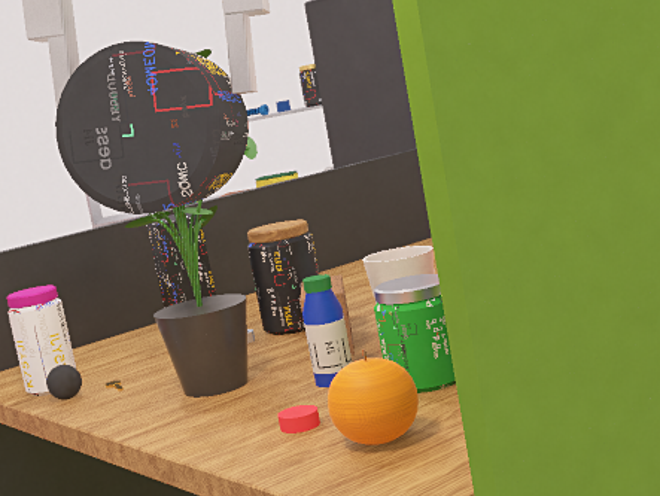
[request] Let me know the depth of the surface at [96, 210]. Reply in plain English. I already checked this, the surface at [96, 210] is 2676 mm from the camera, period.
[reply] That's 2676 mm.
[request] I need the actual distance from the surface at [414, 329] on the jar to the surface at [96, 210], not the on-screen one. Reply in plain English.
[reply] 1884 mm
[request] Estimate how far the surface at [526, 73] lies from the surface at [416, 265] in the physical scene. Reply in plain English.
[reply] I get 505 mm.
